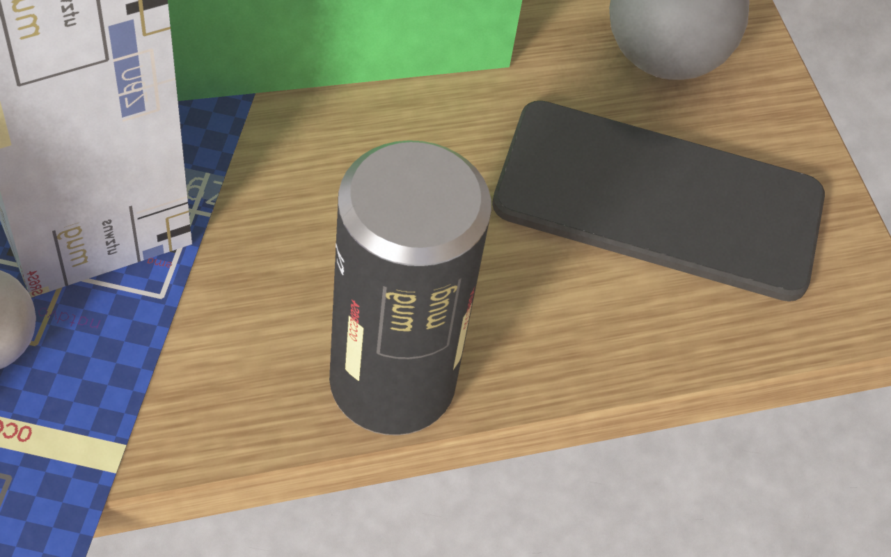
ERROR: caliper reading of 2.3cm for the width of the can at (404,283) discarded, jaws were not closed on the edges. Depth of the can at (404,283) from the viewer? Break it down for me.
Physical span: about 5.1 cm
Opposite edges: (334, 274), (472, 301)
Apparent span = sqrt((472 - 334)^2 + (301 - 274)^2) = 141 px
Focal length: about 1420 px
Depth = focal length * physical span / apparent span = 1420 * 5.1 / 141 = 51.4 cm
